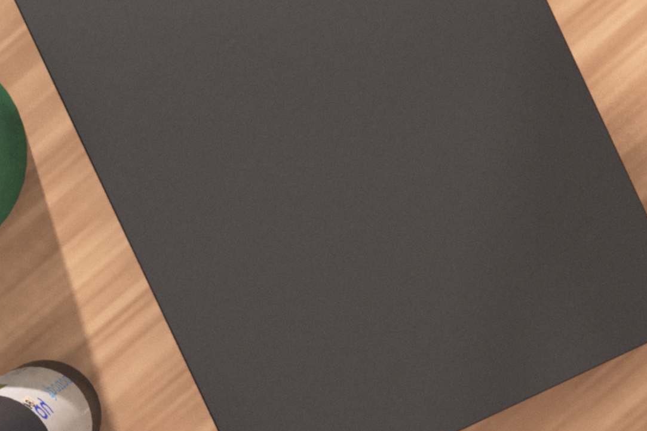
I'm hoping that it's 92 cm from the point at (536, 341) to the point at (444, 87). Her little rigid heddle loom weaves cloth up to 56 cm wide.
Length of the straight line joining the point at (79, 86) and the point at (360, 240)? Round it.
11 cm
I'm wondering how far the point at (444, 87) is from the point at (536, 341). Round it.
9 cm
